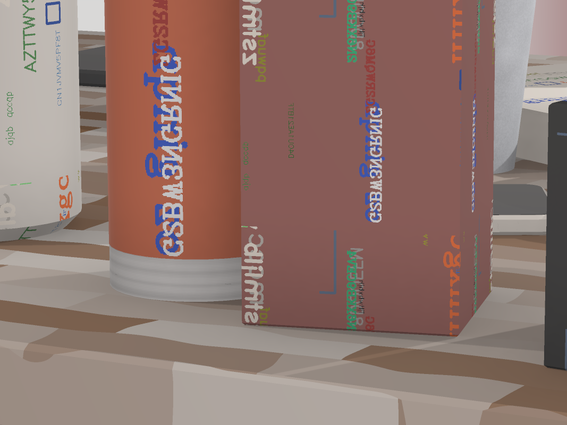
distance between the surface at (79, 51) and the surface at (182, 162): 26.7 inches
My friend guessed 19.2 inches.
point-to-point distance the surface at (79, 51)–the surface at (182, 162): 26.7 inches
